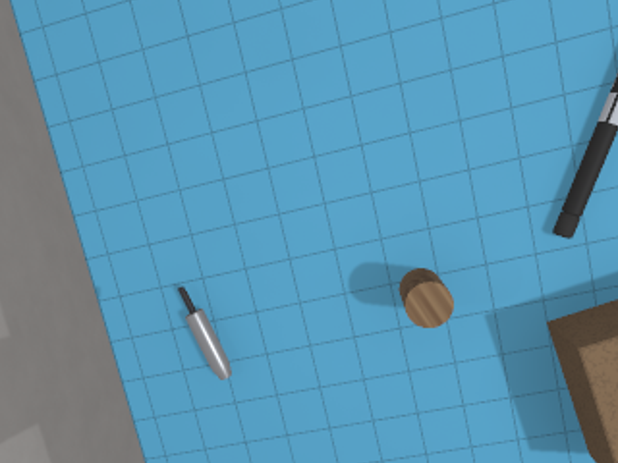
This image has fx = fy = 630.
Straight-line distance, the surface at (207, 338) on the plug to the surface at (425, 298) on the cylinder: 11 cm.
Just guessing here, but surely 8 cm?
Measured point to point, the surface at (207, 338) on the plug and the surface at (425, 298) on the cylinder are 11 cm apart.
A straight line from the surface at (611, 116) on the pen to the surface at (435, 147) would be 7 cm long.
